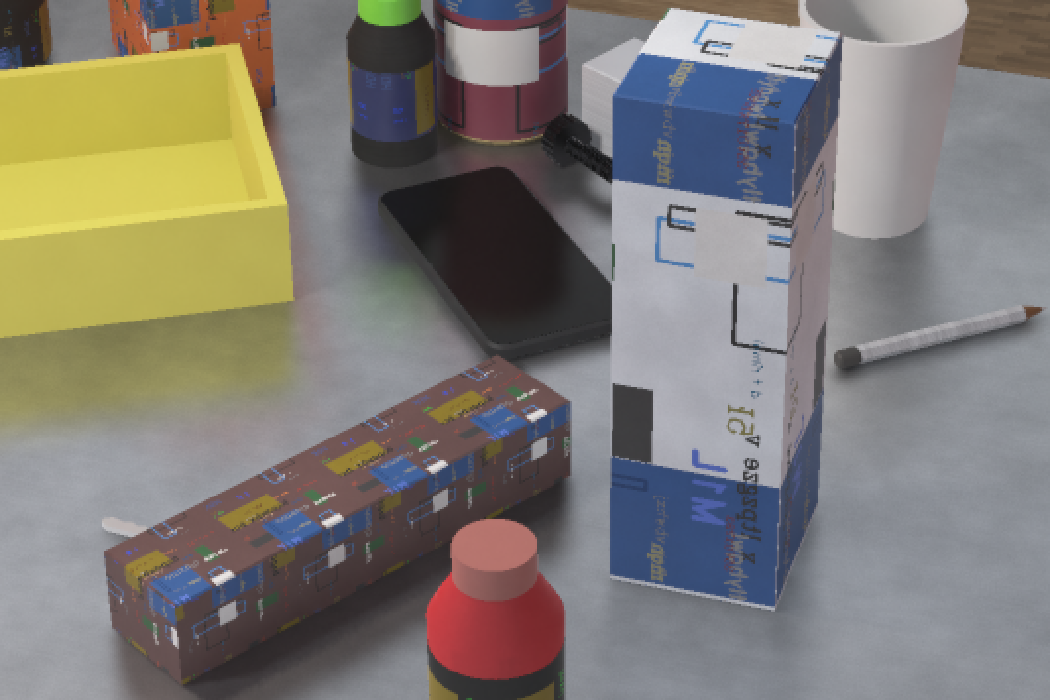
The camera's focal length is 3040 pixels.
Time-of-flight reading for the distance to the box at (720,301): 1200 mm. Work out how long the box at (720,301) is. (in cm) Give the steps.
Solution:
Depth ≈ 120.0 cm (your figure)
Edge pixels: (699, 594), (730, 19)
Apparent size = √((730 - 699)² + (594 - 19)²) = 576 px
Actual size = depth · apparent size / focal length = 120.0 · 576 / 3040 = 22.7 cm
